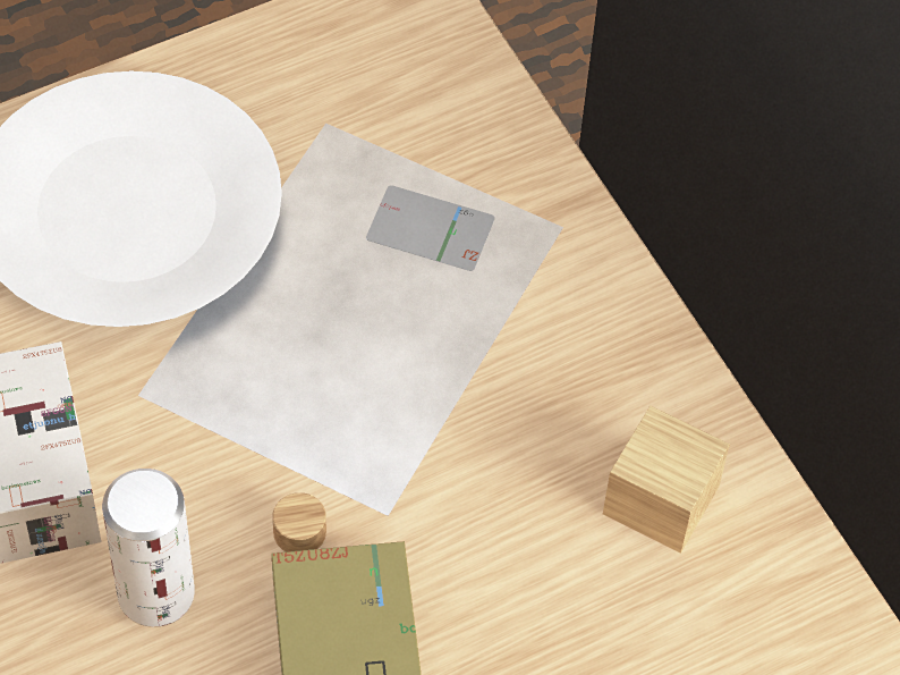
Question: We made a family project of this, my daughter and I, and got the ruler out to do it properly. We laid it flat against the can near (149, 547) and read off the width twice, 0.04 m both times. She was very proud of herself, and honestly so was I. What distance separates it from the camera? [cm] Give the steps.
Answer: Physical size = 4.0 cm (given)
Edge pixels: (110, 554), (189, 541)
Apparent size = sqrt((189 - 110)**2 + (554 - 541)**2) = 80 px
Focal length ~ 2520 px
Depth = focal length * physical size / apparent size = 2520 * 4.0 / 80 = 126.0 cm
